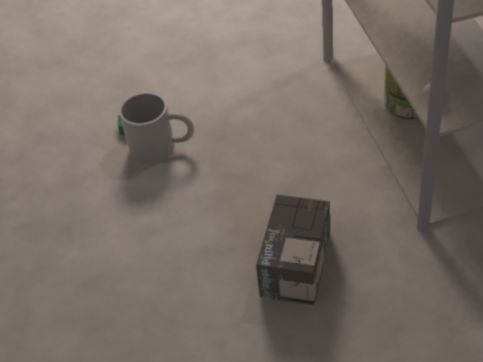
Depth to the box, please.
Estimated at 1092 mm.
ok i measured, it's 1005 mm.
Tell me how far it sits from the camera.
It's 1005 mm, as stated.
